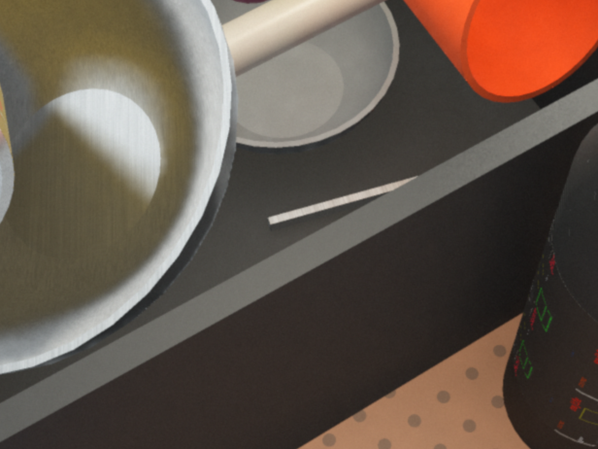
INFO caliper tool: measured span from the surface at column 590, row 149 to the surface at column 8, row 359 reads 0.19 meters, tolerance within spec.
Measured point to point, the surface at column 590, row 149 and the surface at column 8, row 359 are 0.19 meters apart.
